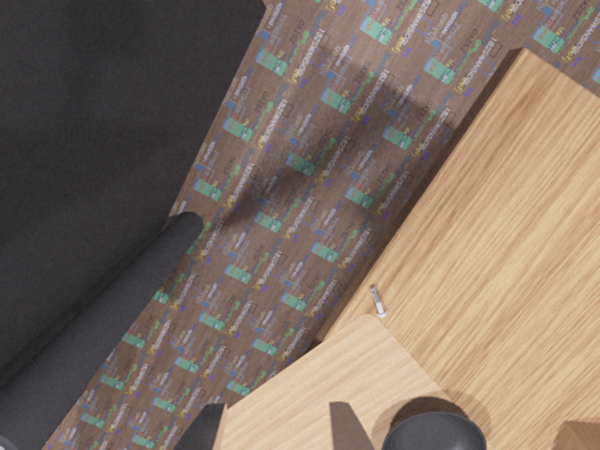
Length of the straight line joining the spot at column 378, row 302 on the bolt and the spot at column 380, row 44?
0.918 m

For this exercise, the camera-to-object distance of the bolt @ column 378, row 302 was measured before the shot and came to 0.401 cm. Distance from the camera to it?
About 0.401 m, going by the photo. Is 0.401 cm a typo?

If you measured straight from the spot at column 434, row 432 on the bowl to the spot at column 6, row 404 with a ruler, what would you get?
0.518 m

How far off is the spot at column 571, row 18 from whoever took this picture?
1.069 m

